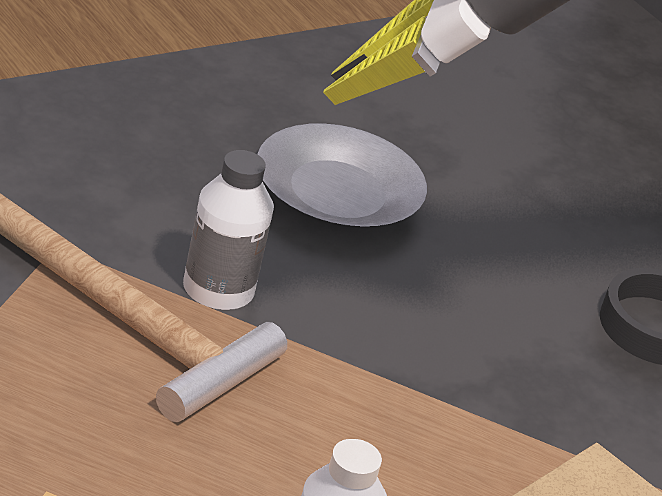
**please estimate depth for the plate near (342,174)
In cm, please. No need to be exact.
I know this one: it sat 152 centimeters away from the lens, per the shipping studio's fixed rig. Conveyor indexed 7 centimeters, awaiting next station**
152 centimeters

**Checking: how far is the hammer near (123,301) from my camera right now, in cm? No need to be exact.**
131 centimeters

